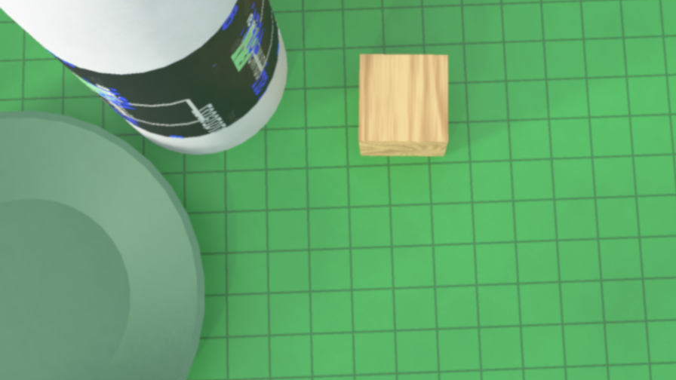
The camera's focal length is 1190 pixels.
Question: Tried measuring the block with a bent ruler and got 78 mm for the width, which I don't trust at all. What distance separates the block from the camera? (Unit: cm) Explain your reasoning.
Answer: True size ~ 3.6 cm
Edge pixels: (359, 105), (447, 105)
Apparent size = 447 - 359 = 88 px
Depth = focal length * true size / apparent size = 1190 * 3.6 / 88 = 48.7 cm
